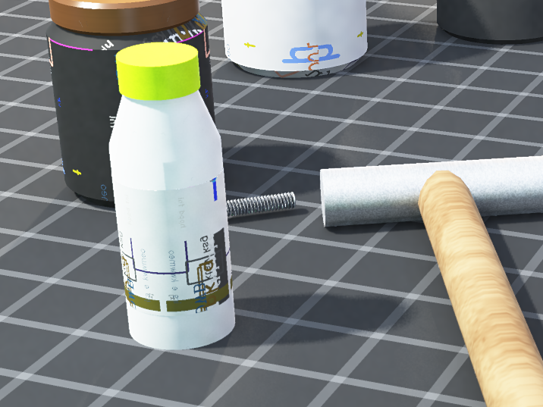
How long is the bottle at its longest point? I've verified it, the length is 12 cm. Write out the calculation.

Real size = 12.0 cm (given)
So the length is 12.0 cm.
